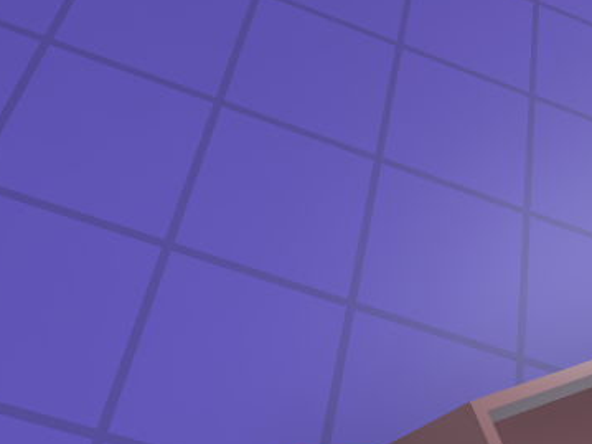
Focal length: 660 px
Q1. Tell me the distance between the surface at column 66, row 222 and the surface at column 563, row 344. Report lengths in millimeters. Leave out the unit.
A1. 153

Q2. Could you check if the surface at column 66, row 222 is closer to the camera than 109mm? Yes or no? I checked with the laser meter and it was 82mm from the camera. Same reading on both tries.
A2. yes

